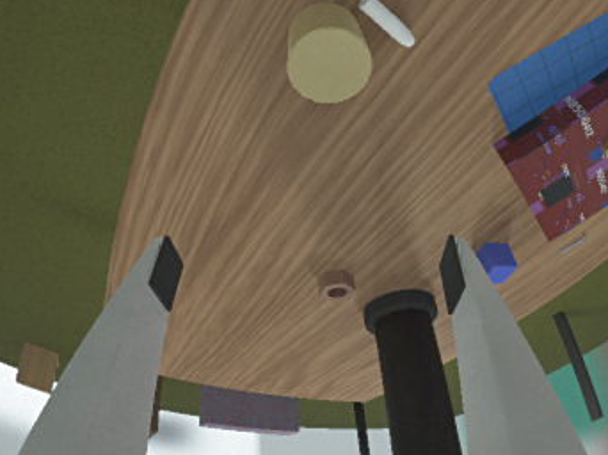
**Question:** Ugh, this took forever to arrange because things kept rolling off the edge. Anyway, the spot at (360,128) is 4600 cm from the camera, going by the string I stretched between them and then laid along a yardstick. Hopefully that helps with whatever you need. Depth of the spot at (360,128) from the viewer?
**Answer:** About 25 cm, going by the photo. Is 4600 cm a typo?

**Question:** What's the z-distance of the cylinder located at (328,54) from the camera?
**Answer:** 16.3 cm

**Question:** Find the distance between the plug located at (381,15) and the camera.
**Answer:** 17.9 cm

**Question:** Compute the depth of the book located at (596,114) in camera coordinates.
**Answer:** 20.4 cm

